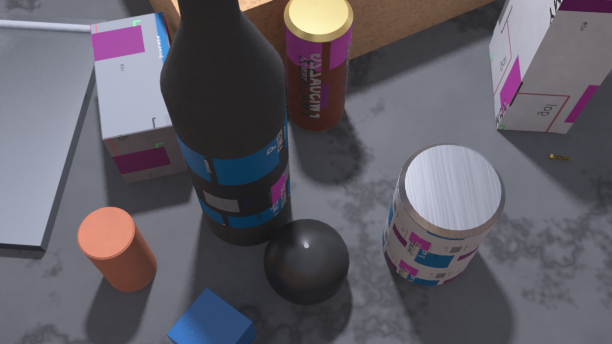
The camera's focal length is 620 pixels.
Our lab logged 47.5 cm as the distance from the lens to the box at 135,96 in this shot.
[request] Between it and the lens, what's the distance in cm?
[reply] 47.5 cm
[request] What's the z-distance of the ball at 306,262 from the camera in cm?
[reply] About 42.4 cm
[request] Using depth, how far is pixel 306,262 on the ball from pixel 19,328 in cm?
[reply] About 22.4 cm
